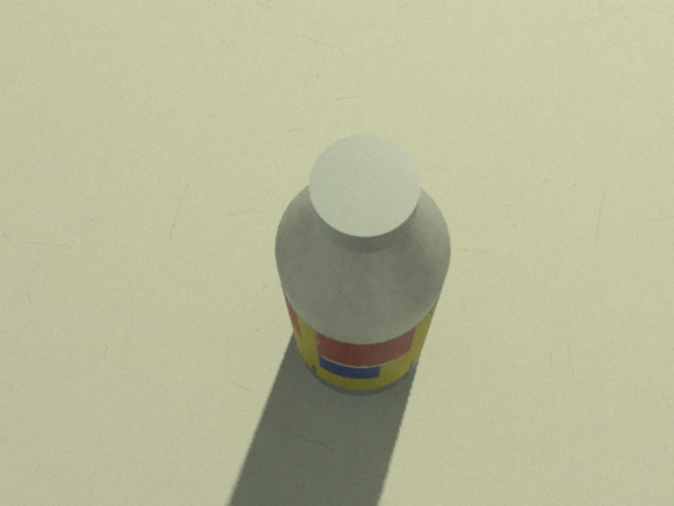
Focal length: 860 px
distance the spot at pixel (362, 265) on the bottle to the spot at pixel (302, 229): 23 mm
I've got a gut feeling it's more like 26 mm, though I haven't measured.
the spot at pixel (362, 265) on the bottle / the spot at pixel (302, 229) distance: 23 mm
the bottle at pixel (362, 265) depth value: 247 mm
